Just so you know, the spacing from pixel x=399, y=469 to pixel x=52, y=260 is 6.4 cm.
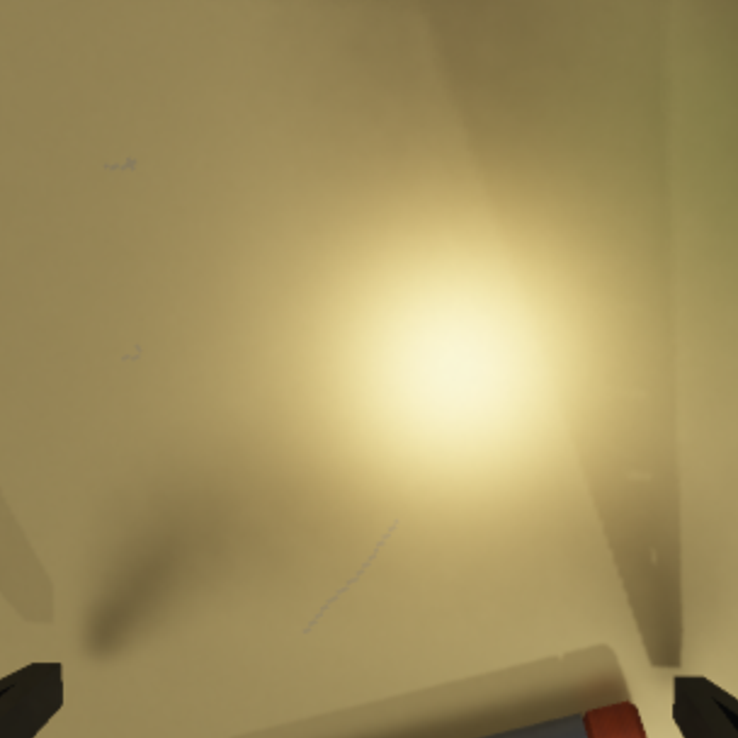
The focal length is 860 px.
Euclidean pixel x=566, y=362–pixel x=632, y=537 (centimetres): 3
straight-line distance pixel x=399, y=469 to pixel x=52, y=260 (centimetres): 6.4
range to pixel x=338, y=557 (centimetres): 13.9
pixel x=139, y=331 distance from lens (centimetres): 13.9
